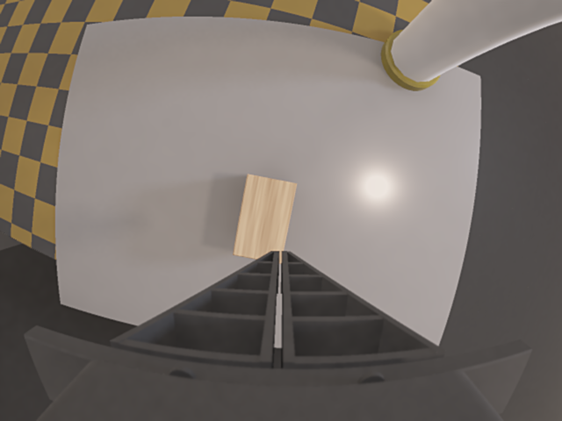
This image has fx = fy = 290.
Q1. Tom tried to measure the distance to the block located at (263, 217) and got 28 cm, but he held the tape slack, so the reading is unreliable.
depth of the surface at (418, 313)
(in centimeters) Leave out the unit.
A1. 38.7

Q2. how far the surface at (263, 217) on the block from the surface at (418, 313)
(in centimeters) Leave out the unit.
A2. 28.8

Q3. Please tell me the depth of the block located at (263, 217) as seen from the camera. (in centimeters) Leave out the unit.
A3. 29

